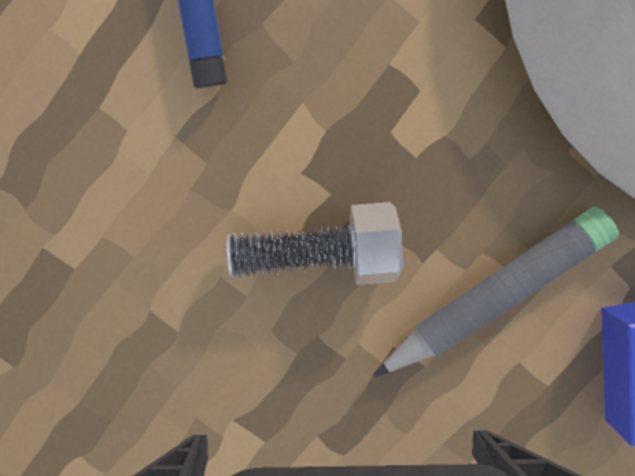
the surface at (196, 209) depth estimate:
0.287 metres
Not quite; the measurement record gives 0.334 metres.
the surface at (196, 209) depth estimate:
0.334 metres
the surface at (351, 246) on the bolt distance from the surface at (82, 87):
0.158 metres
